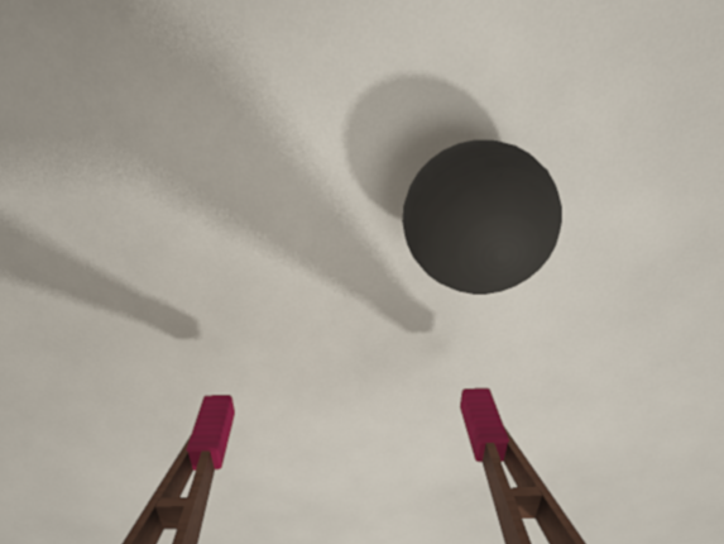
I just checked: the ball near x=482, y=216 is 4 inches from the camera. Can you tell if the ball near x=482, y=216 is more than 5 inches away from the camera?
Nope.
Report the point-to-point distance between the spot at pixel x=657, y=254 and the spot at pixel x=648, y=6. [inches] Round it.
I get 3 inches.
